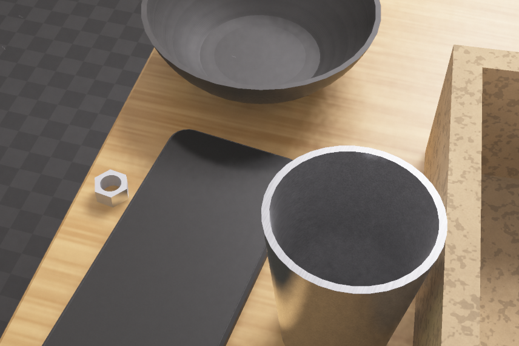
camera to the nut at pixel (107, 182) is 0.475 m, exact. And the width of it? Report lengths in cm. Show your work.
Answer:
Depth = 47.5 cm (from the question)
Endpoints: (94, 188), (127, 188)
Span in the image = 127 − 94 = 33 px
Focal length ≈ 830 px
Real span = depth × span in the image / focal length = 47.5 × 33 / 830 = 1.9 cm
